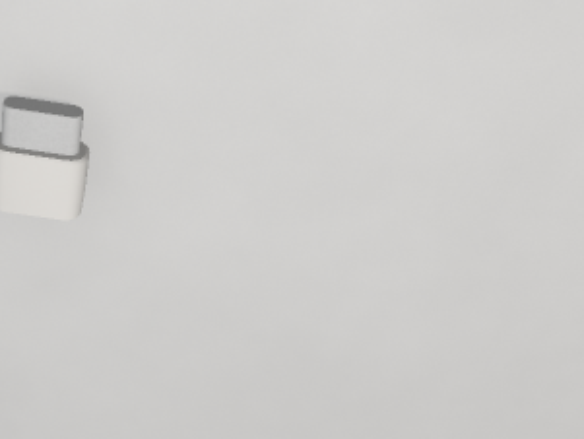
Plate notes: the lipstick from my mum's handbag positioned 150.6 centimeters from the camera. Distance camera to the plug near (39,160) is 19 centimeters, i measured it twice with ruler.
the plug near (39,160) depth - 19 centimeters
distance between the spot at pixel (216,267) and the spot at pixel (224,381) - 4.2 centimeters
